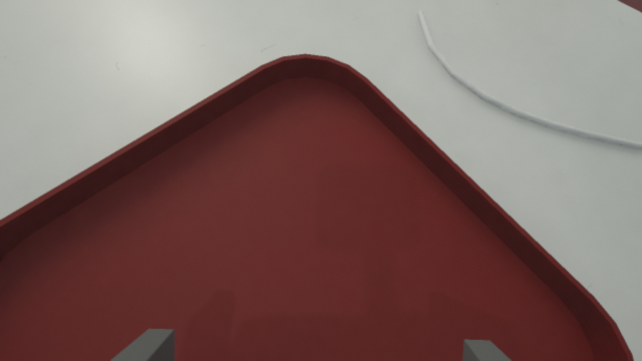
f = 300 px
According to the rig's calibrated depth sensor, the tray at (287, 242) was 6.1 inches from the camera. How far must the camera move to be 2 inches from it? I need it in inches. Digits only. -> 4.1
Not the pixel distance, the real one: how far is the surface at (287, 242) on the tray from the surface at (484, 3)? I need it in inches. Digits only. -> 9.7
